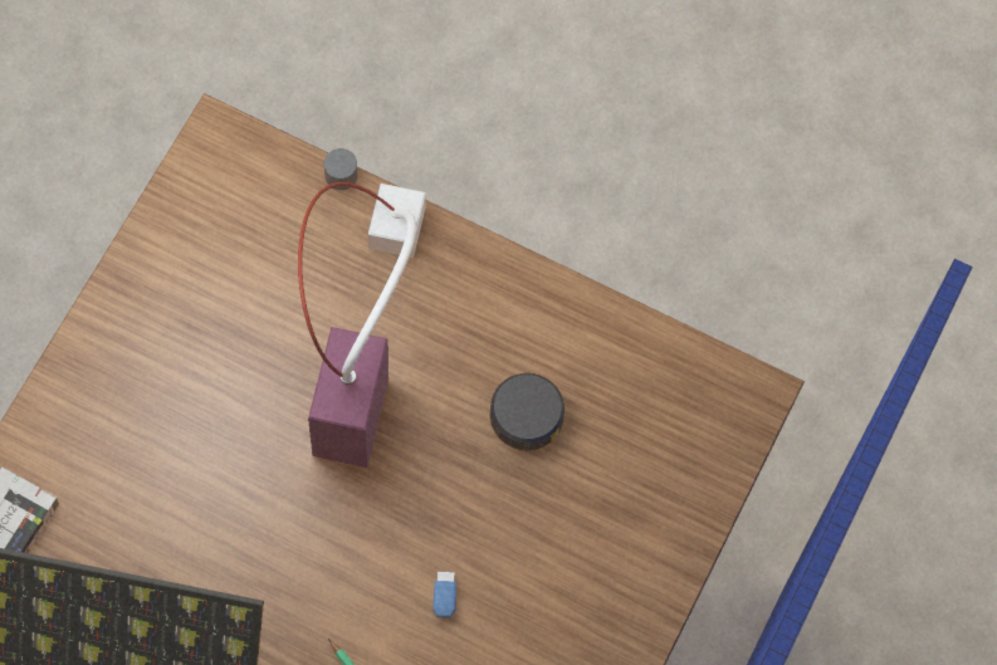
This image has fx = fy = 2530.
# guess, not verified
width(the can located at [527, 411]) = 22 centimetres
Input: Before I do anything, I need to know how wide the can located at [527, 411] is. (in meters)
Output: 0.08
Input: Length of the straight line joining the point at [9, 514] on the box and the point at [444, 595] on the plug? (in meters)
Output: 0.5
